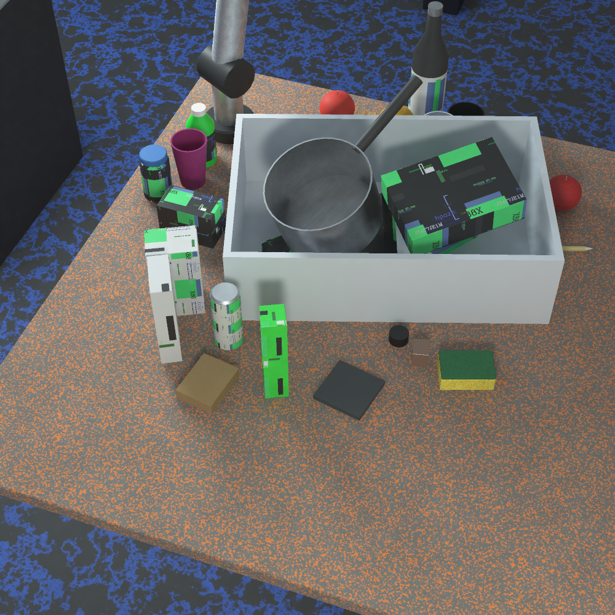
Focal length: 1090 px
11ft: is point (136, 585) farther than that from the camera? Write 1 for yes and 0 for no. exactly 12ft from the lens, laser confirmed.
1
